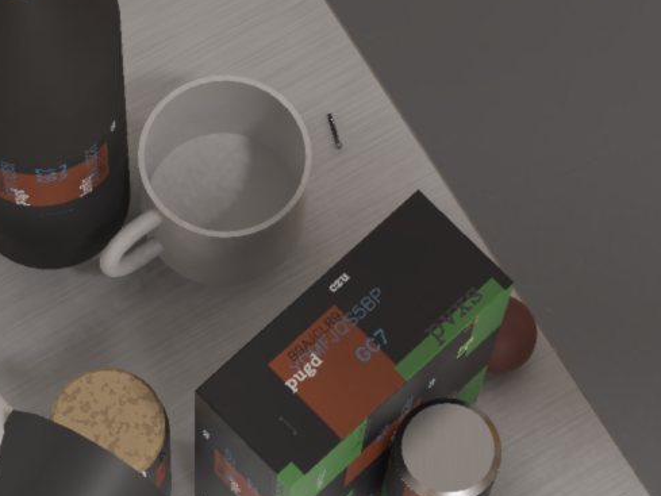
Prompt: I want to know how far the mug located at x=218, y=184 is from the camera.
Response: 5.3 feet

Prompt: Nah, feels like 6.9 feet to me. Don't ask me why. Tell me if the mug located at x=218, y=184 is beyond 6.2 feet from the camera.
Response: nope

